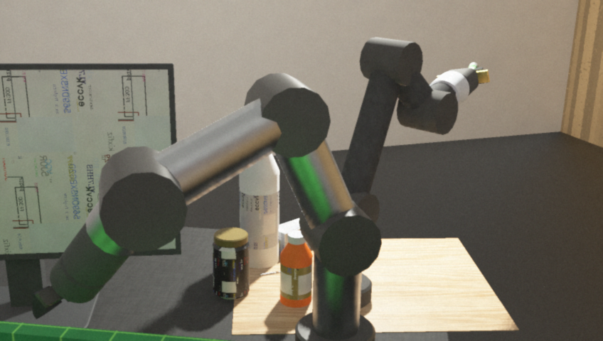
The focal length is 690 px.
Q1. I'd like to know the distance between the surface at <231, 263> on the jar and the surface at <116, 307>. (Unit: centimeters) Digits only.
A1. 21.2

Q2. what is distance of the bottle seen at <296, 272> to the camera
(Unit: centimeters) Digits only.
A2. 117.5

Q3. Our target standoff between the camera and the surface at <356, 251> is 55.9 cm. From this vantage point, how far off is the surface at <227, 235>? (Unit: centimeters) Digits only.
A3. 120.1

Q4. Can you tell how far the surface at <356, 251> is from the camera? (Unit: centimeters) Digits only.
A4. 97.9

